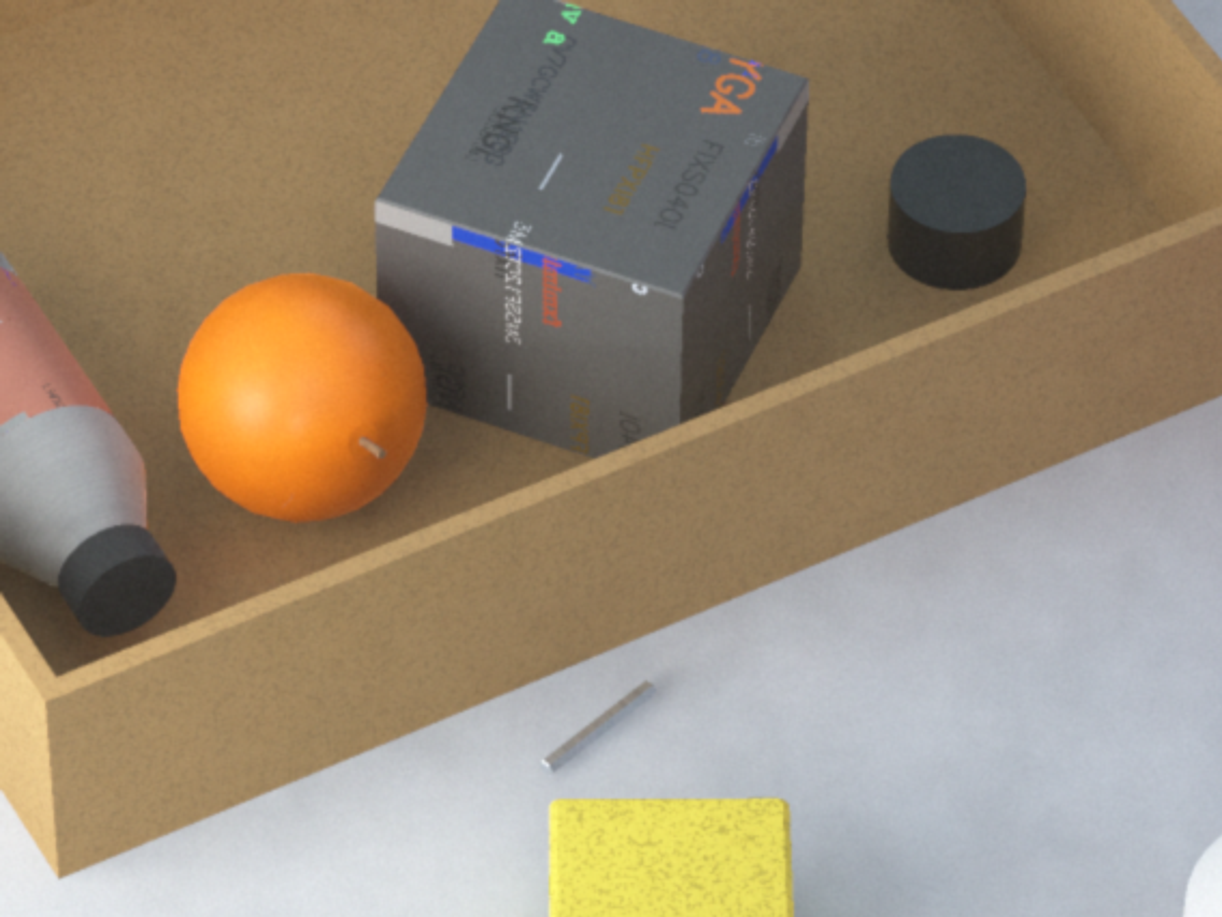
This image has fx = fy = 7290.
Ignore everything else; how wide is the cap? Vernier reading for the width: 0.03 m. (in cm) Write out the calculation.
Real size ≈ 3.0 cm, as given
No estimate is needed, so the answer is 3.0 cm.
